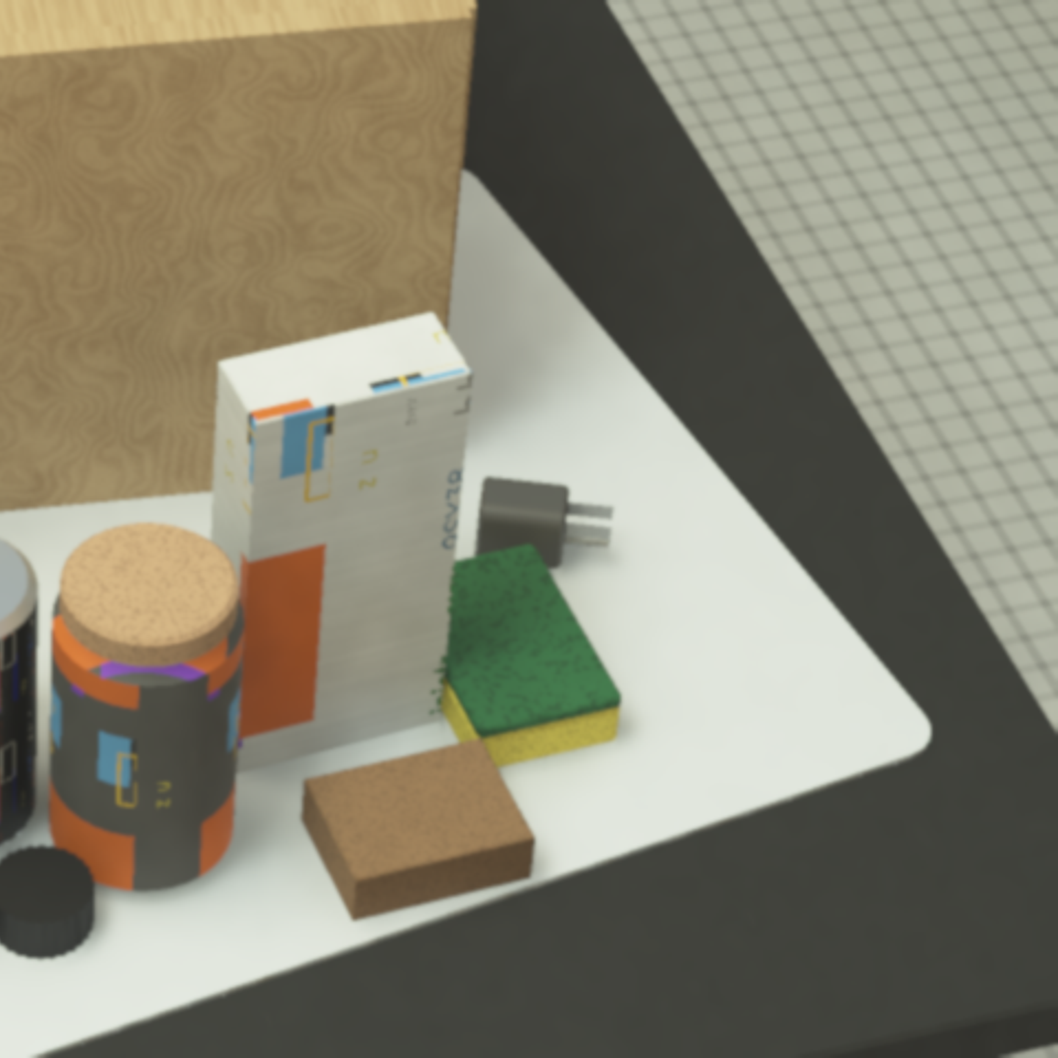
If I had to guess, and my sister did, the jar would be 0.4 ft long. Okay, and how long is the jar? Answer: 0.5 ft
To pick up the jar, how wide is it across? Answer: 0.2 ft
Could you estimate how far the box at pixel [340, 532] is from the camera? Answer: 5.7 ft
